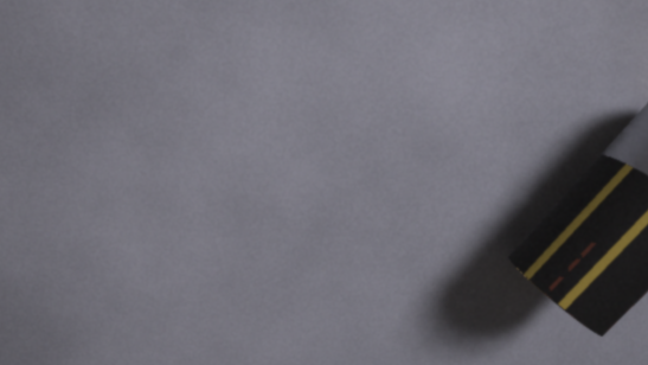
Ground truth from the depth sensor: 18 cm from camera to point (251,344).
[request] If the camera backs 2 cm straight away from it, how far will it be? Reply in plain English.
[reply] That comes to 20 cm.
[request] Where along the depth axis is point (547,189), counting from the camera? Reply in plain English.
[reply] Relative to the camera, point (547,189) sits at a depth of 16.5 cm.
